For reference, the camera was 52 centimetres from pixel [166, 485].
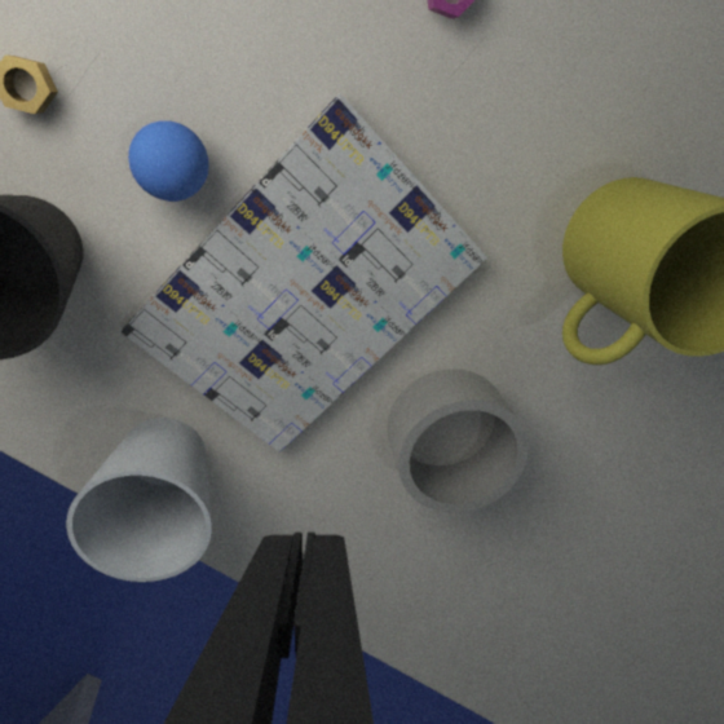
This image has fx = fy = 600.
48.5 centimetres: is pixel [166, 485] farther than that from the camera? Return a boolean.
True
